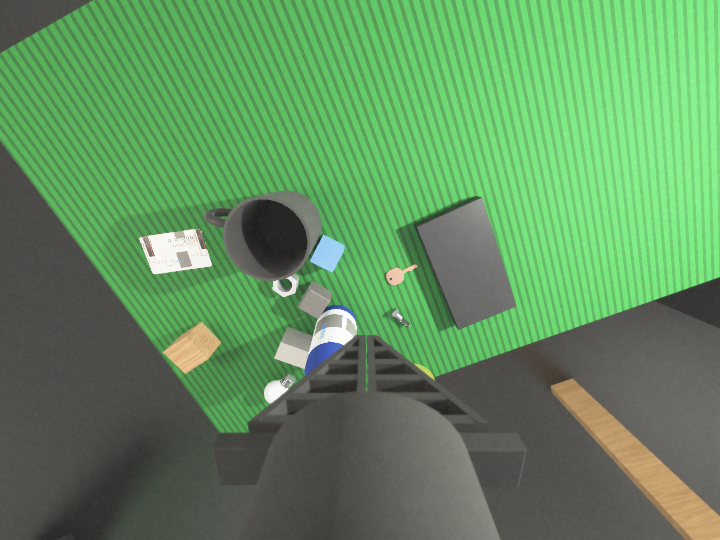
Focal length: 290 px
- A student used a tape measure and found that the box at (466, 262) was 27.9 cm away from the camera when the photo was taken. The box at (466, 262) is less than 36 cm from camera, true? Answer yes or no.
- Yes
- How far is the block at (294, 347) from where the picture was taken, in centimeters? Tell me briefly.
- 28.9 cm.
